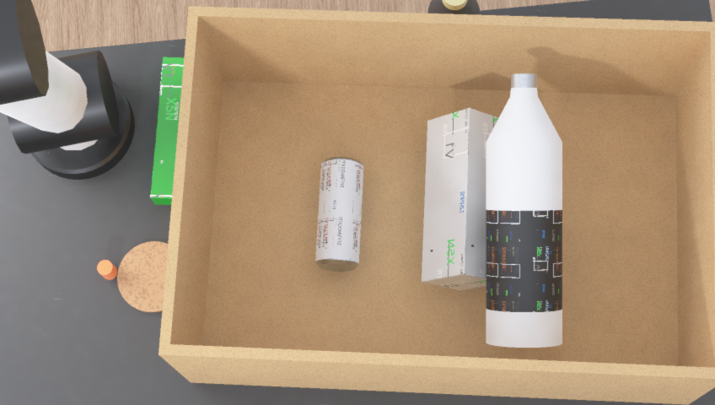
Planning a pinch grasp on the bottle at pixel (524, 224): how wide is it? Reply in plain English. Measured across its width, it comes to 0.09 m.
The true width of the bottle at pixel (524, 224) is 0.09 m.
